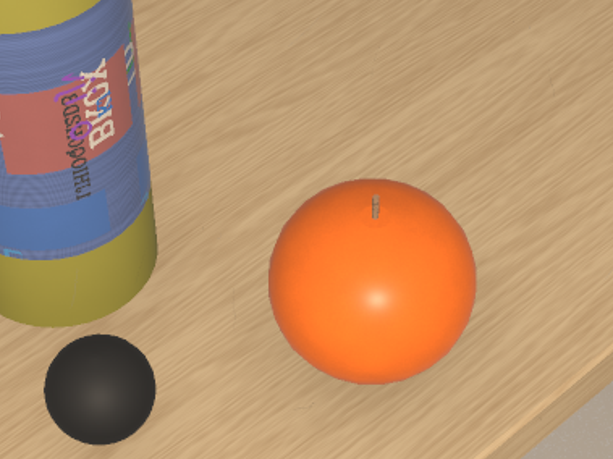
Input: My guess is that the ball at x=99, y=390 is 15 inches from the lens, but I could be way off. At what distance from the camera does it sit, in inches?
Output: 22.6
